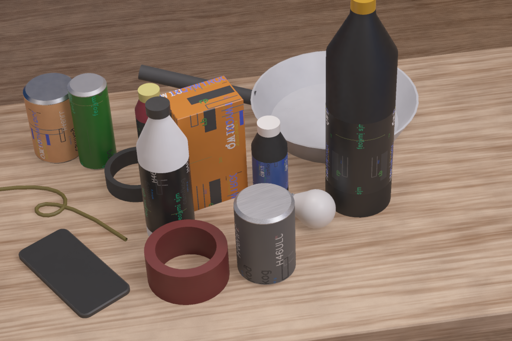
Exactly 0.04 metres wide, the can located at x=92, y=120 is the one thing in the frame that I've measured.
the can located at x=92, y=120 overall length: 0.11 metres
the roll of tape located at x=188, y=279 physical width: 0.08 metres
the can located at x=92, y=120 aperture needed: 0.04 metres
